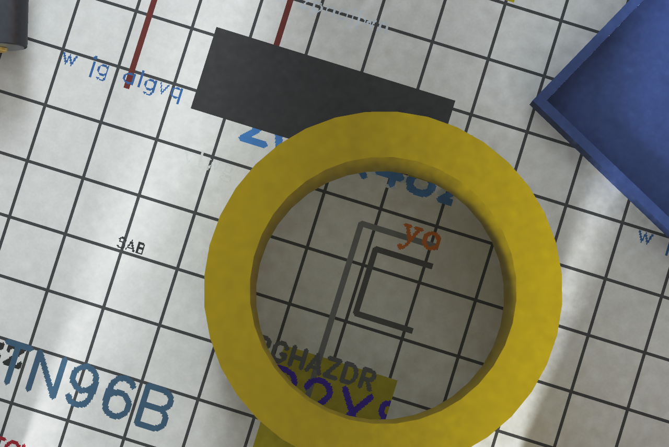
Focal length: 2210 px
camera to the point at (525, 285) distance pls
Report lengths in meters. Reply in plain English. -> Maybe 0.63m.
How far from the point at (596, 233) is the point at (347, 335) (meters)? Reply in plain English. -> Somewhere around 0.082m.
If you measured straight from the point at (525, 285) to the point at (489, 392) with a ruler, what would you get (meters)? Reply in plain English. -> Close to 0.032m.
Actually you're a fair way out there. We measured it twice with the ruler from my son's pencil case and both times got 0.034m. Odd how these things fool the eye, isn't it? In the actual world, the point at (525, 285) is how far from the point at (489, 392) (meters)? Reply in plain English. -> Straight line: 0.034m.
